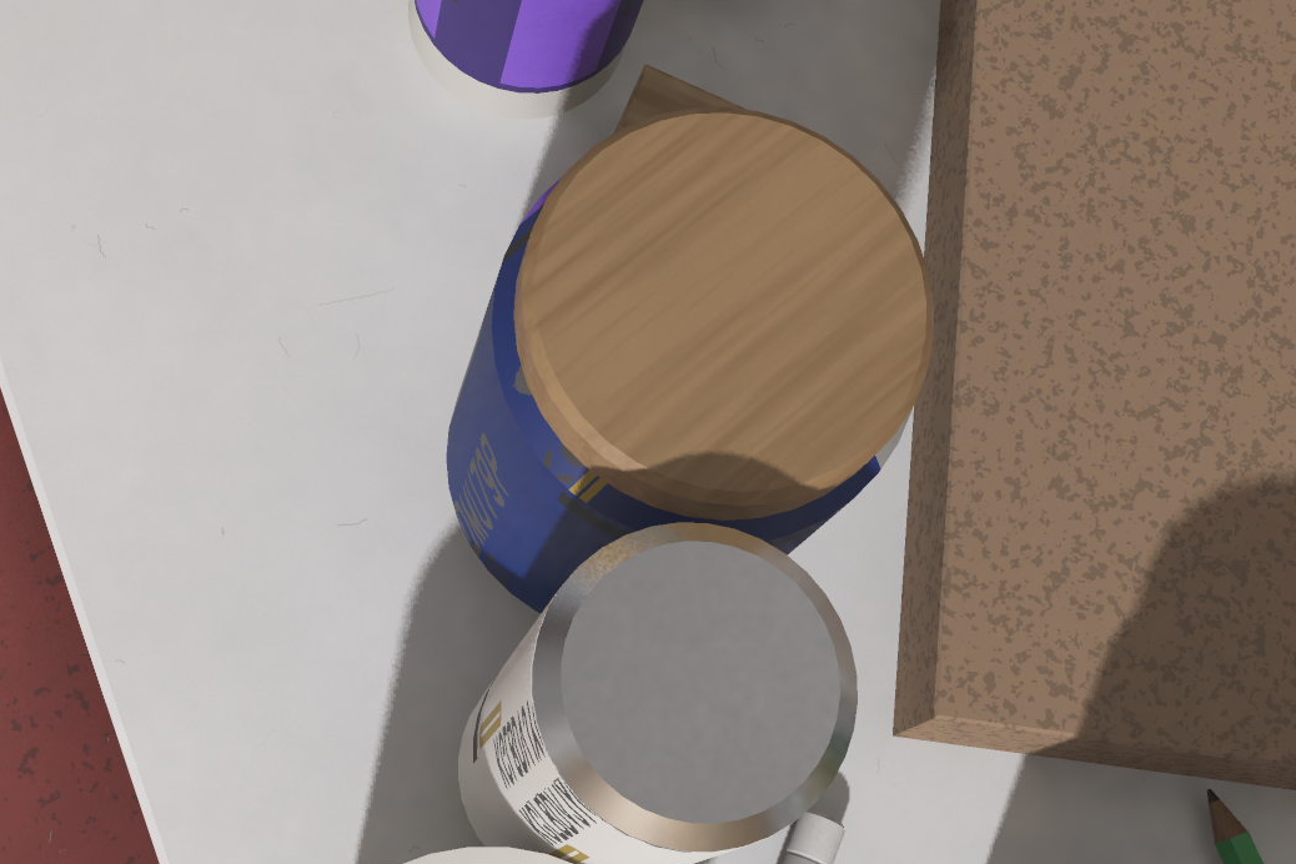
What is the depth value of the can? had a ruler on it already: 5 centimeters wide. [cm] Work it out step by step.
True size: about 5.0 cm (your figure)
Opposite edges: (532, 625), (797, 817)
Size in the image = sqrt((797 - 532)^2 + (817 - 625)^2) = 327 px
Focal length: about 2100 px
Depth = focal length * true size / size in the image = 2100 * 5.0 / 327 = 32.1 cm
